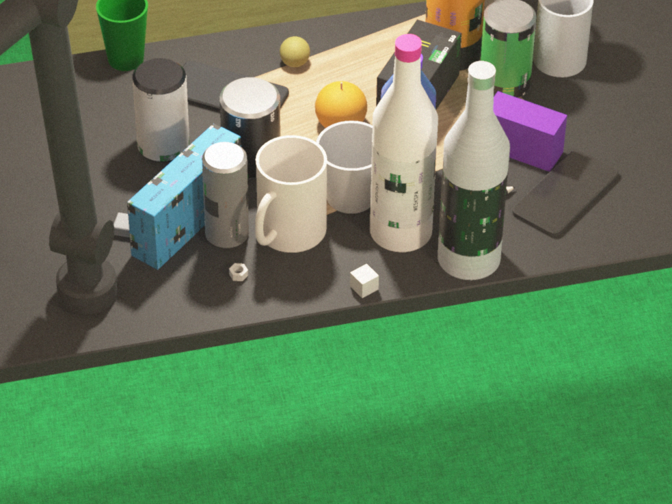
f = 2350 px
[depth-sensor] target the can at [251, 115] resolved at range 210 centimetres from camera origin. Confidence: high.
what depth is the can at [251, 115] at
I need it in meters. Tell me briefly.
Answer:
From what you told me, 2.1 metres.
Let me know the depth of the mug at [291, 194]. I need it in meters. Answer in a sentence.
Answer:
It's 2.04 metres away.
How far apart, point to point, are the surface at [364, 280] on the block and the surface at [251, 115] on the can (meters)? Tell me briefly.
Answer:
Straight line: 0.19 metres.
